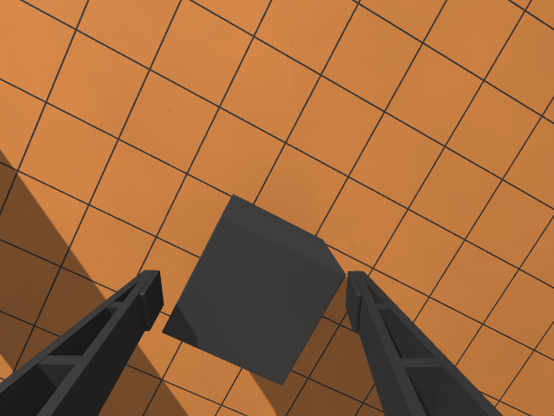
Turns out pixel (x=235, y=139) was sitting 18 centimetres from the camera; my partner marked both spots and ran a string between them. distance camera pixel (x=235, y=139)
18 centimetres

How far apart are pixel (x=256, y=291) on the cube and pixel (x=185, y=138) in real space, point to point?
8.8 centimetres

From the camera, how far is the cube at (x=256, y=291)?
13.8 centimetres

